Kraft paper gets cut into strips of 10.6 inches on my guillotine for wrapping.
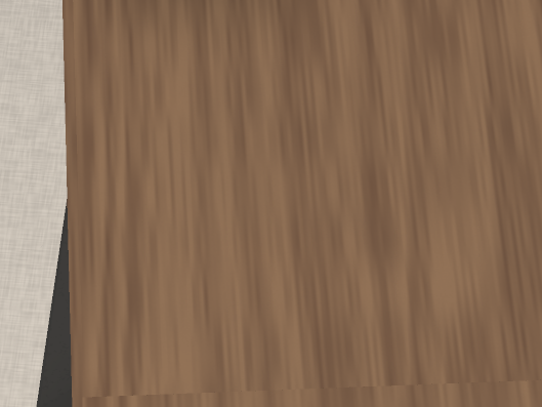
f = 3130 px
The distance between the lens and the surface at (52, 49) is 117.5 inches.
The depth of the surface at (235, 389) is 42.2 inches.
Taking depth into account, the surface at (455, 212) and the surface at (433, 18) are 3.6 inches apart.
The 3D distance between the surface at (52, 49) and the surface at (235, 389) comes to 76.1 inches.
